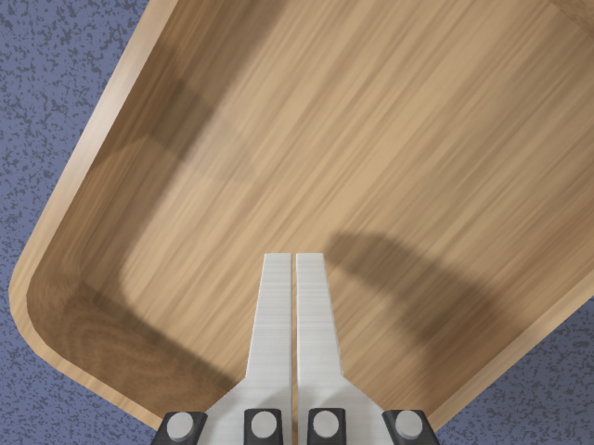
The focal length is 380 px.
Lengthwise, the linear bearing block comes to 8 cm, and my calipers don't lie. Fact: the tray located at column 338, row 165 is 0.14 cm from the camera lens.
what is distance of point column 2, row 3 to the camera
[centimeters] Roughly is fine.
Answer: 12 cm
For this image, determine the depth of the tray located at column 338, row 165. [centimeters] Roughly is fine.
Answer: 0.14 cm can't be right. It looks like about 12 cm.
